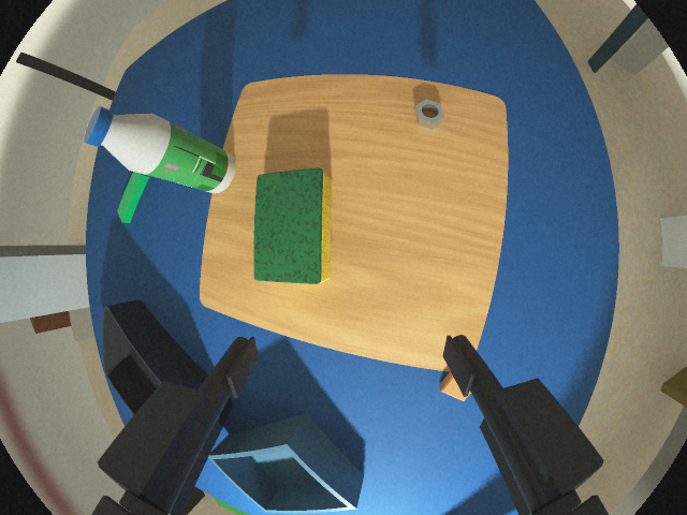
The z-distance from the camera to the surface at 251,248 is 24.8 cm.
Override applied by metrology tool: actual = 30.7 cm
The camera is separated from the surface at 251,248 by 30.7 cm.
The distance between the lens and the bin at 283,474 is 31.4 cm.
